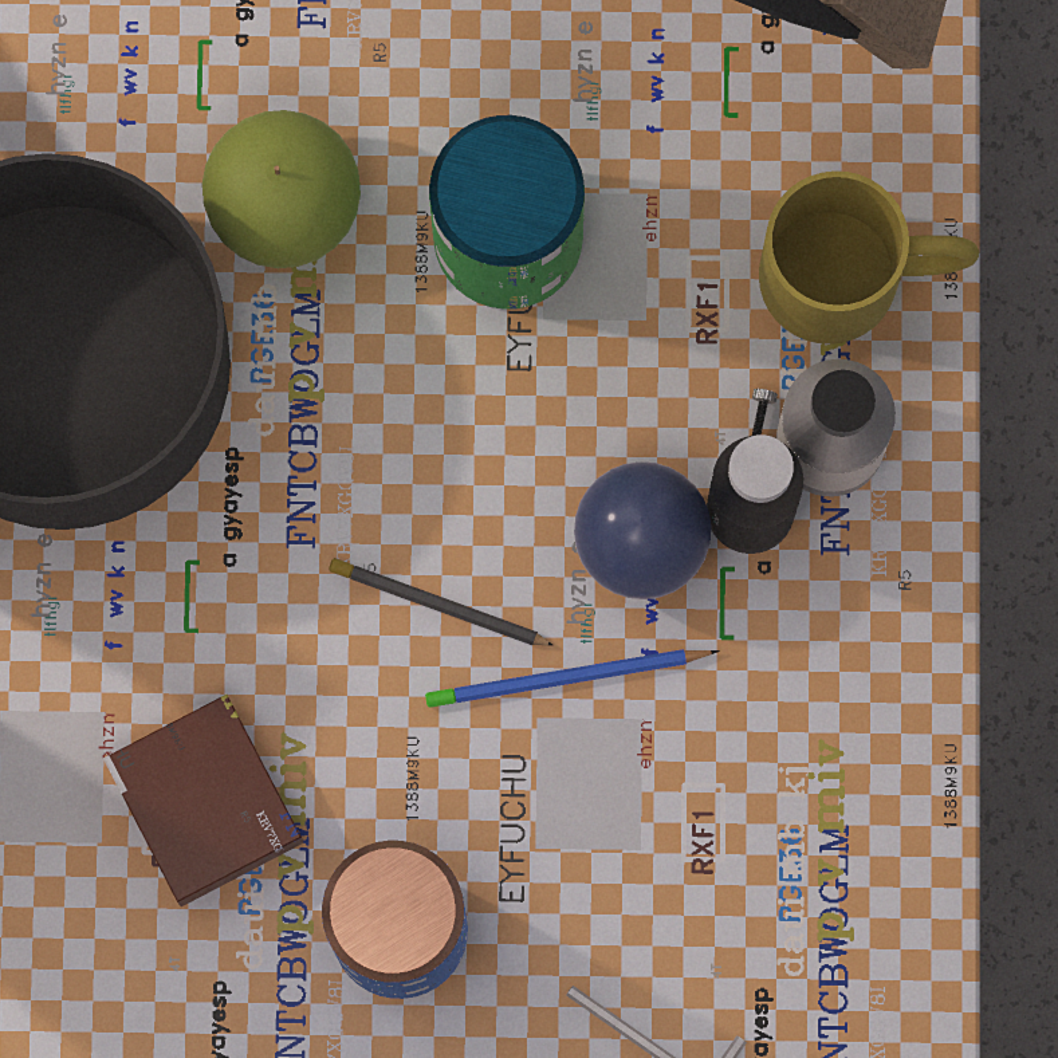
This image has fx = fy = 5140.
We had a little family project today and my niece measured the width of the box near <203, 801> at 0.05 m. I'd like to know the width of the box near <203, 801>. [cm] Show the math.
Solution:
Actual size = 5.0 cm, as given
So the width is 5.0 cm.
